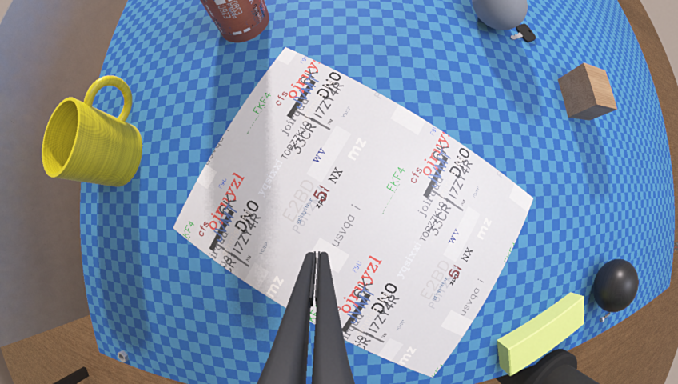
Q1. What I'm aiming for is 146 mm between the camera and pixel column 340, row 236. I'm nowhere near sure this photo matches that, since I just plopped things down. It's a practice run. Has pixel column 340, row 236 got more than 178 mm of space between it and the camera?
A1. yes

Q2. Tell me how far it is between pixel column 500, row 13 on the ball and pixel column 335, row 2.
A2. roughly 179 mm

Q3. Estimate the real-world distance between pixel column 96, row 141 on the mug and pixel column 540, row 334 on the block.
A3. roughly 458 mm

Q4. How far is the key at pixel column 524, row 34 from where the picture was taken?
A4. roughly 240 mm

